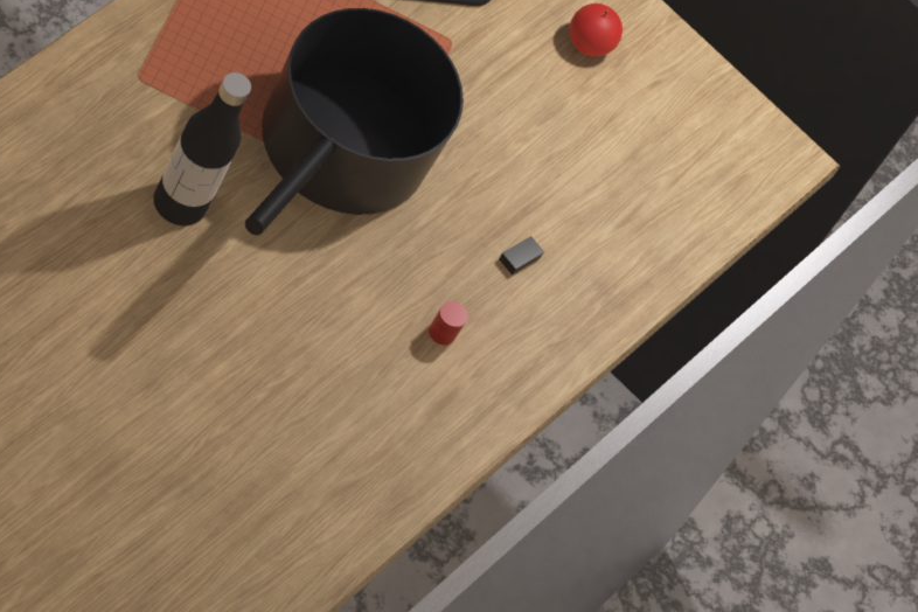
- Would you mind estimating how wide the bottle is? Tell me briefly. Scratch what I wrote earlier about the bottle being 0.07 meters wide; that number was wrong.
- Width-wise, the bottle comes in at 0.06 meters.
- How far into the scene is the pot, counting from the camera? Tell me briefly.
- The z-distance from the camera to the pot is 4.17 meters.
